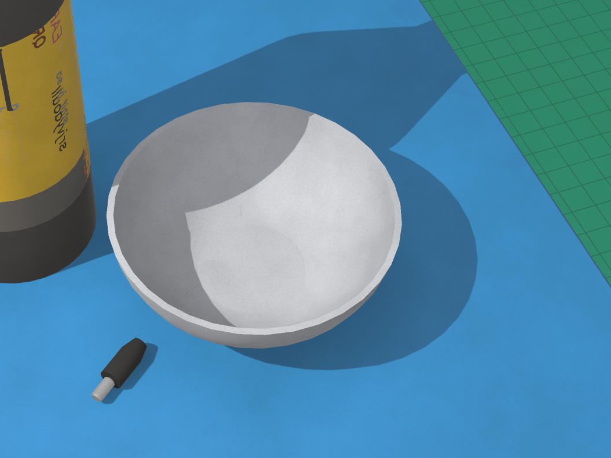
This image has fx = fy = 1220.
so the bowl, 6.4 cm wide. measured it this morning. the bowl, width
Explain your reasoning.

True size = 6.4 cm (from the question)
Answer: 6.4 cm
